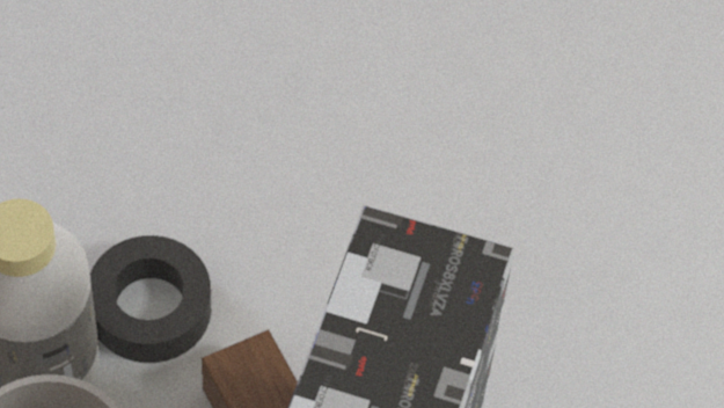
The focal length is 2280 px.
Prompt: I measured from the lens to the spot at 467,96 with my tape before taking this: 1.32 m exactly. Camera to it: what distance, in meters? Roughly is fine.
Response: 1.32 m

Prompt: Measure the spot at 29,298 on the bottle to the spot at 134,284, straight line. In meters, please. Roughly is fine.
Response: 0.14 m

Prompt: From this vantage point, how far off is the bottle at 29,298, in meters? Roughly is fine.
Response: 1.11 m

